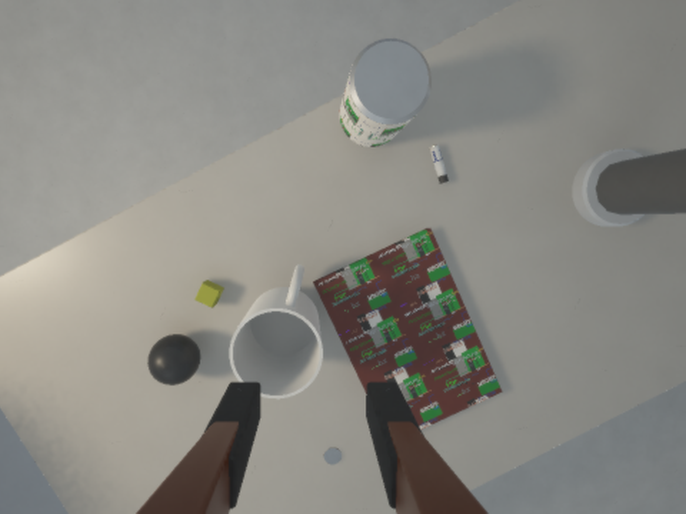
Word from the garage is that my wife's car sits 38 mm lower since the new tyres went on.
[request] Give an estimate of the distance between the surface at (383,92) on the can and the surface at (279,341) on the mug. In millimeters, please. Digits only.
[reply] 298
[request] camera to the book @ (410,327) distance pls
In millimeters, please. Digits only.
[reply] 460
